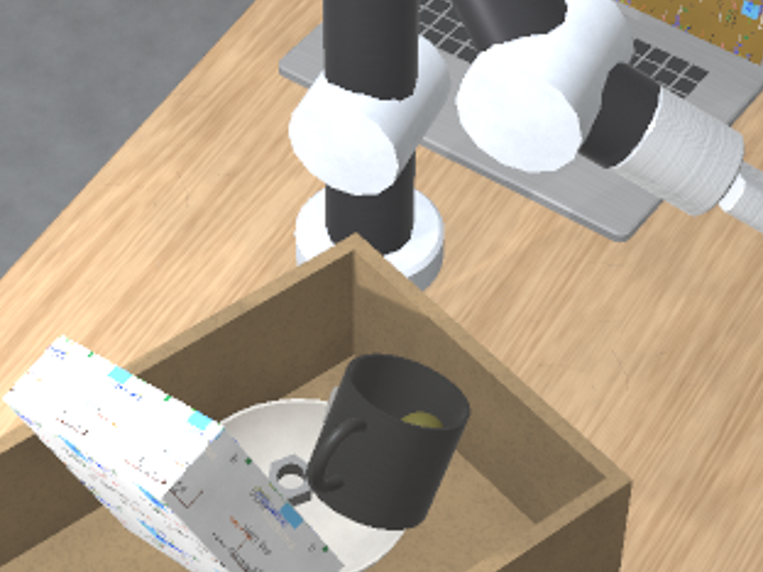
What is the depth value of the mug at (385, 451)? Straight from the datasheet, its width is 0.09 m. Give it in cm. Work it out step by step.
Real size ≈ 9.0 cm, as given
Endpoints: (328, 417), (447, 468)
Apparent size = √((447 - 328)² + (468 - 417)²) = 129 px
Focal length ≈ 2420 px
Depth = focal length · real size / apparent size = 2420 · 9.0 / 129 = 168.8 cm
